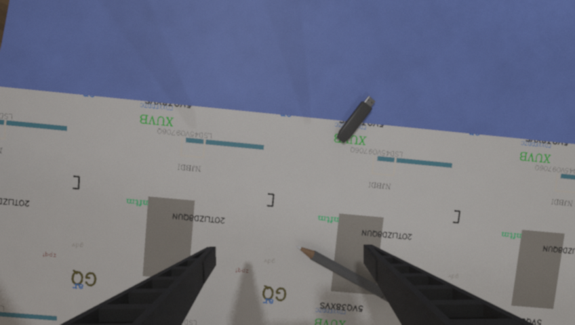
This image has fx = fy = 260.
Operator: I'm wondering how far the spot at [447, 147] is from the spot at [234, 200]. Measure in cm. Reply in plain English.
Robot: Looks like 19.8 cm.
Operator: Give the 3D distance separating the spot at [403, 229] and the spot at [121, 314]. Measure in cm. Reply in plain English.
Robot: Straight line: 22.3 cm.
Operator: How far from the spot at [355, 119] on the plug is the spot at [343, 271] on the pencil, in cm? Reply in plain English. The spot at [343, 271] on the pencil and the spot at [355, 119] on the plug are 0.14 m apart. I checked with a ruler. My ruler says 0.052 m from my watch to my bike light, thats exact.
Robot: It's 14 cm.
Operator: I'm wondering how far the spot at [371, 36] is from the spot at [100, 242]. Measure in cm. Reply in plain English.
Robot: Straight line: 31.4 cm.
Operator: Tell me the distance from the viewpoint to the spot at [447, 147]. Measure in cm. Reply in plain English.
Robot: That's 24.8 cm.
